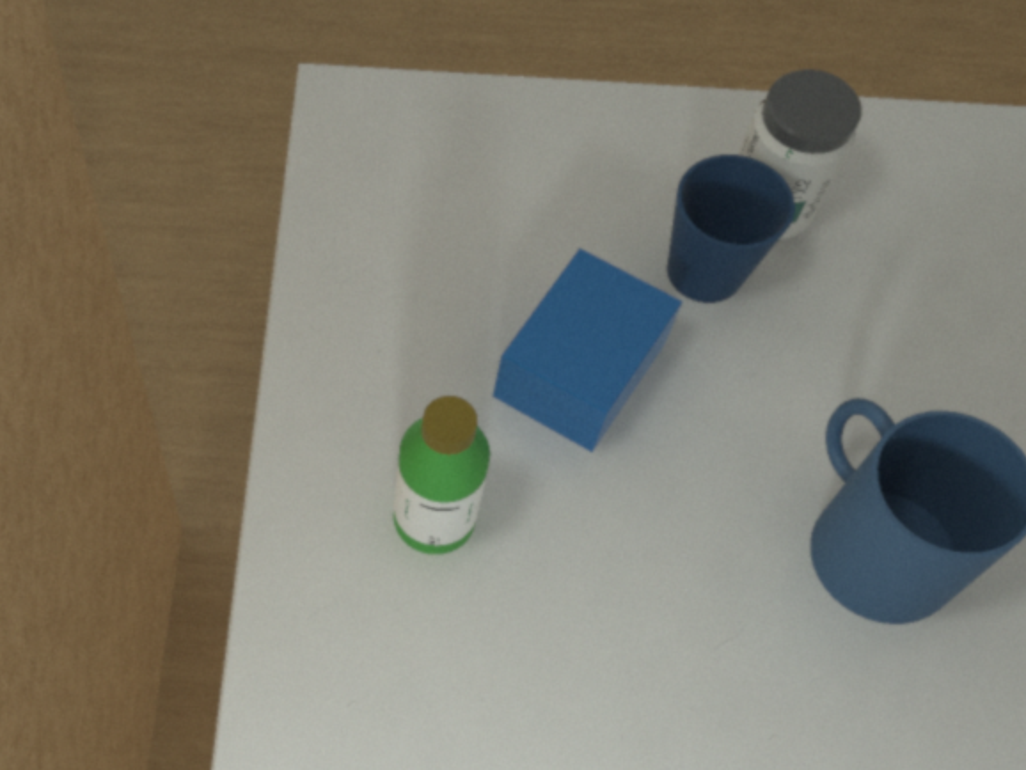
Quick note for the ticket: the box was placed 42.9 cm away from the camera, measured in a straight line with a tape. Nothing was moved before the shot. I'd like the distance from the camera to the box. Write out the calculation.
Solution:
Depth = 42.9 cm (from the question)
Answer: 42.9 cm
